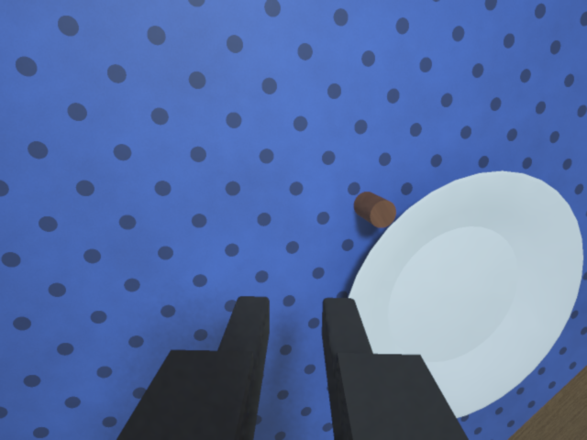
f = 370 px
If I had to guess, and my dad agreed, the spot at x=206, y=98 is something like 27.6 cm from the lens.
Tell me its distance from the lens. Roughly 21.1 cm.
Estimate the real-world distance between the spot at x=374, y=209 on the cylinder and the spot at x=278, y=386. Roughly 15.9 cm.
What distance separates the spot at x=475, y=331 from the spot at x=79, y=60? Roughly 34.9 cm.
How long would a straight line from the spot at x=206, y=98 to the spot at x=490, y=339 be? Roughly 30.9 cm.
